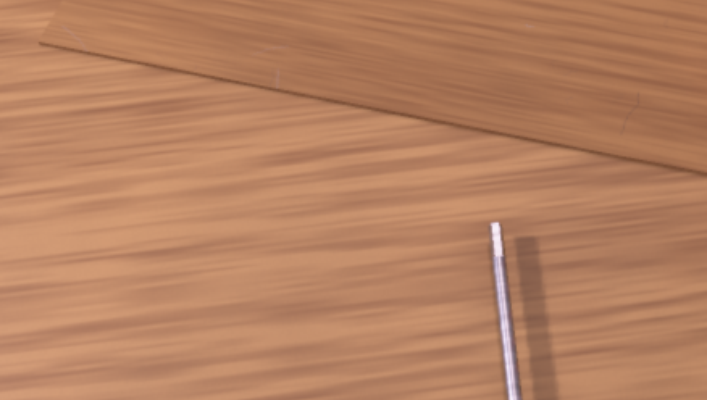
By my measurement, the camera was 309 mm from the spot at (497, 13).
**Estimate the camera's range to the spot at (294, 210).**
285 mm

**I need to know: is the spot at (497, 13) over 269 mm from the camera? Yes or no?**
yes

